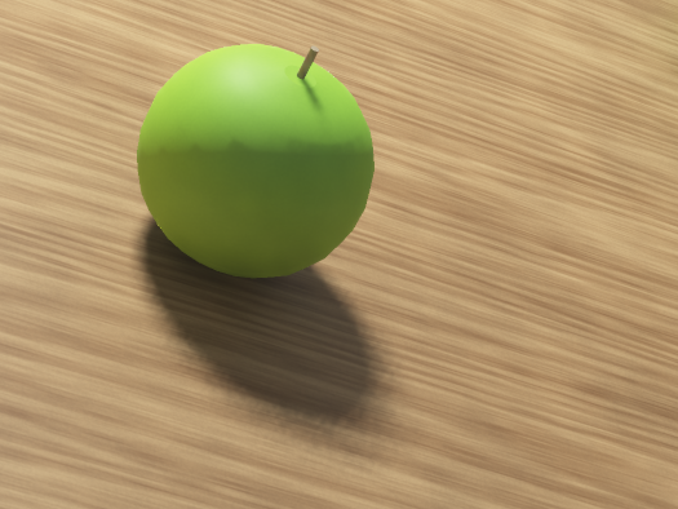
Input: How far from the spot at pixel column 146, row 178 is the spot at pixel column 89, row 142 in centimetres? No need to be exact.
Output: 5 cm
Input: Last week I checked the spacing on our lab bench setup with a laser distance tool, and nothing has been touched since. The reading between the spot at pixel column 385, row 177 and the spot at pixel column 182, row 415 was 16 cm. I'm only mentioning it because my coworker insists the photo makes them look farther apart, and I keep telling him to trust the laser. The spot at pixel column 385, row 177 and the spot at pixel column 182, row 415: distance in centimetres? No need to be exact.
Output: 16 cm
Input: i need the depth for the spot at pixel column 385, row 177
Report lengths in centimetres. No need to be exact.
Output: 85 cm
